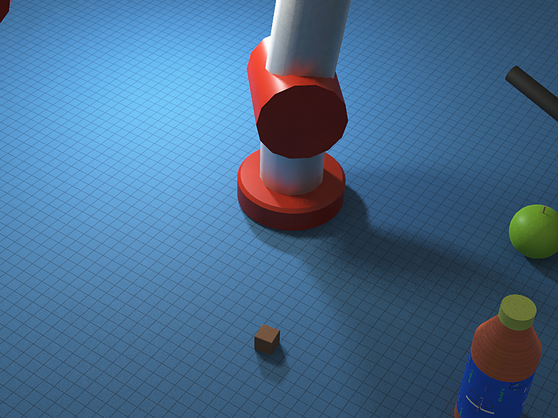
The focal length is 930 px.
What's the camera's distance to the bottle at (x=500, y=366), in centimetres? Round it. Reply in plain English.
The camera sees the bottle at (x=500, y=366) at a depth of 81 centimetres.

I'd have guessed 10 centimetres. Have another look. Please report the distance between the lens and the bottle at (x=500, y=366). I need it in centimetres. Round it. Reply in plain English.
Seen from the camera, the bottle at (x=500, y=366) lies at a depth of 81 centimetres.

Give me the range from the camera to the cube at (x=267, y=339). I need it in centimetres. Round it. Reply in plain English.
The cube at (x=267, y=339) has a depth from the camera of 94 centimetres.

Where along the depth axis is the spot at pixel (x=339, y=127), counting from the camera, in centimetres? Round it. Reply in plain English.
The range from the camera to the spot at pixel (x=339, y=127) is 100 centimetres.

